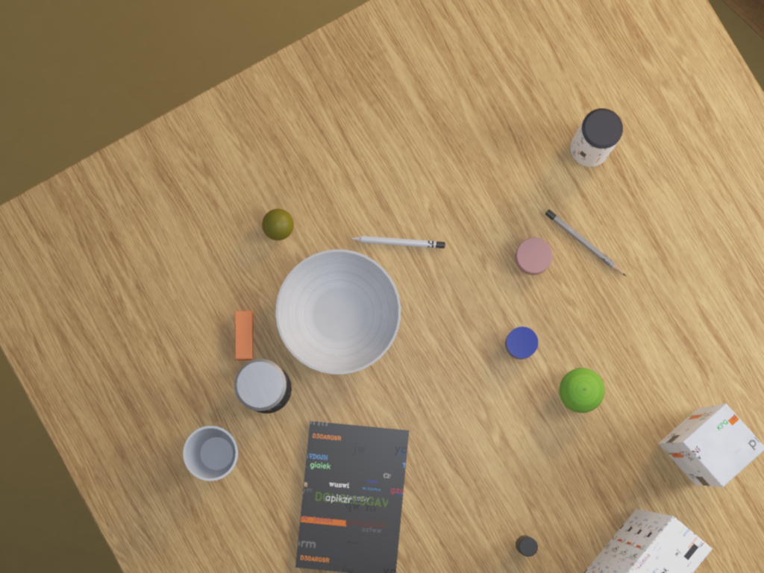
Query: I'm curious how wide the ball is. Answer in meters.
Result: 0.04
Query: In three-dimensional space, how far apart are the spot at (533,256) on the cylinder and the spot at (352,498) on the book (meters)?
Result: 0.4
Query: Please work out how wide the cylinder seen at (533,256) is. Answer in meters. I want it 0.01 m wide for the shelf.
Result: 0.05
